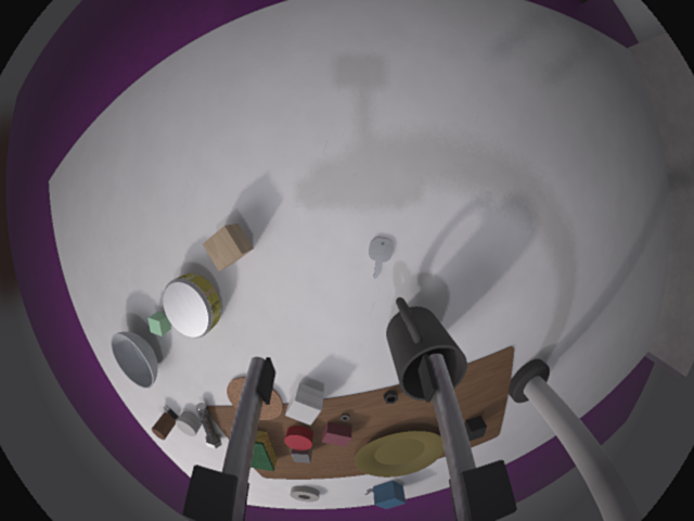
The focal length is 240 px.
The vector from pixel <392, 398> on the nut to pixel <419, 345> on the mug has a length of 0.168 m.
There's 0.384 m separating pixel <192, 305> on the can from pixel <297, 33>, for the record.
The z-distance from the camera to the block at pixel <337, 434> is 0.316 m.
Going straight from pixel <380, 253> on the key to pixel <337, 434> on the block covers 0.288 m.
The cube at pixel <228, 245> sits 0.244 m from the camera.
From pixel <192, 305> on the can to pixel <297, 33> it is 0.384 m.
